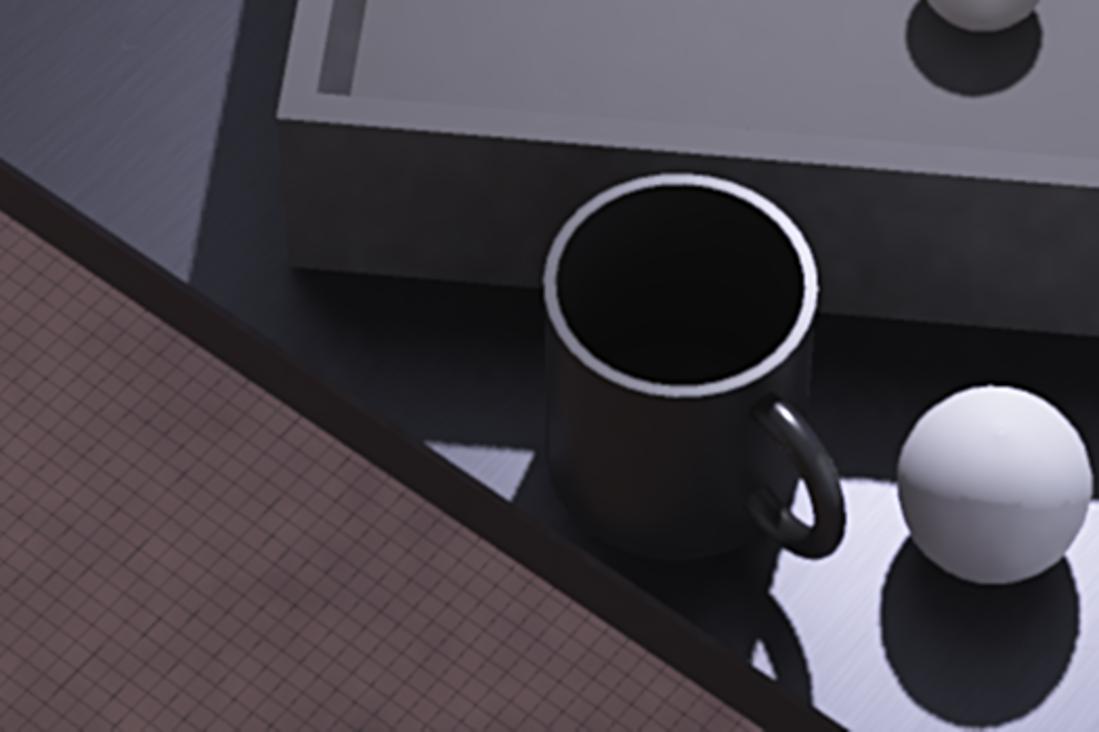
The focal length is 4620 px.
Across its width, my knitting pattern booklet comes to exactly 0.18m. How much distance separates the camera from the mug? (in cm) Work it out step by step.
Physical size ≈ 7.6 cm
Opposite edges: (546, 367), (810, 367)
Apparent size = 810 - 546 = 264 px
Distance = focal length × physical size / apparent size = 4620 × 7.6 / 264 = 133.0 cm
